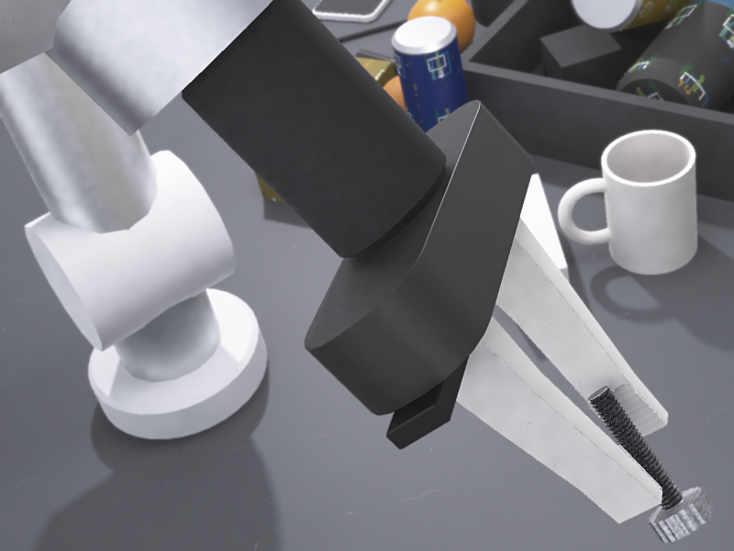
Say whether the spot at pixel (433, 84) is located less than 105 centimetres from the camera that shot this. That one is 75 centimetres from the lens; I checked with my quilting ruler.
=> Yes.
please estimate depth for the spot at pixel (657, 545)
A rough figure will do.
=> 57 centimetres.
